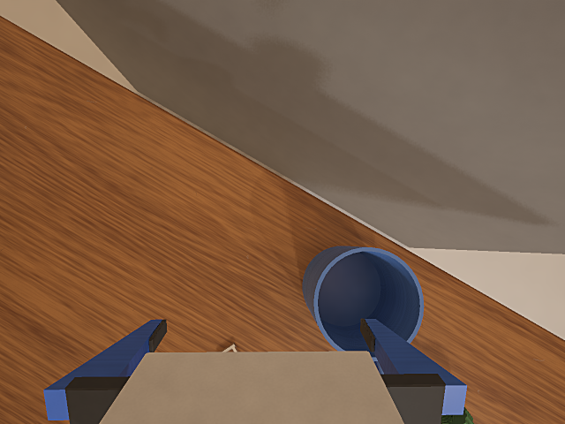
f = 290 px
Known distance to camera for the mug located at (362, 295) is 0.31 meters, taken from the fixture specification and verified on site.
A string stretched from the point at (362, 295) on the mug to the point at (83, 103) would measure 0.378 meters.
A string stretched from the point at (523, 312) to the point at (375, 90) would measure 1.28 meters.
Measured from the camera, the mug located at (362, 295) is 0.31 meters away.
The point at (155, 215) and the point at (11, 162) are 0.169 meters apart.
